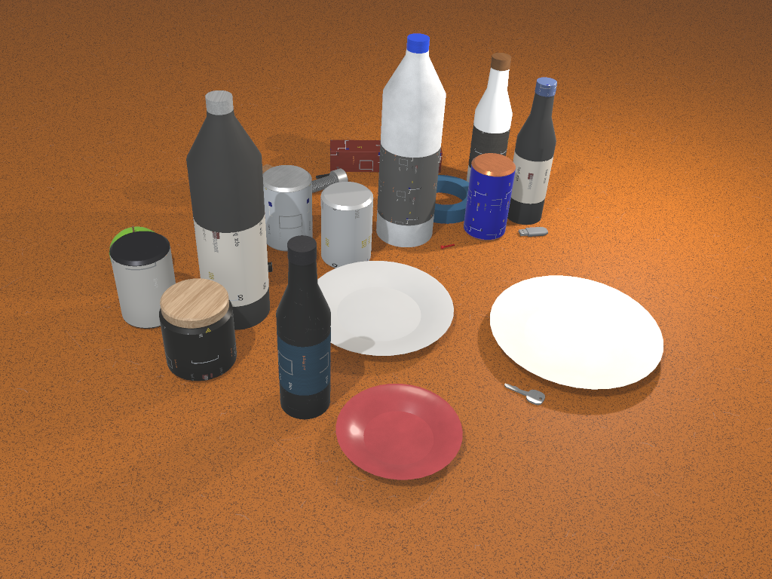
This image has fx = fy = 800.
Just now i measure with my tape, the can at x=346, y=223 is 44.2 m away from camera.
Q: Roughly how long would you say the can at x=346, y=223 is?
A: Estimated 4.6 inches.
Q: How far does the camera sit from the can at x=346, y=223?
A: I think there's been a mix-up: it looks like 44.2 inches, not 44.2 m.
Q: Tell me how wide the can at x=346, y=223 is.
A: Around 2.8 inches, I'd say.
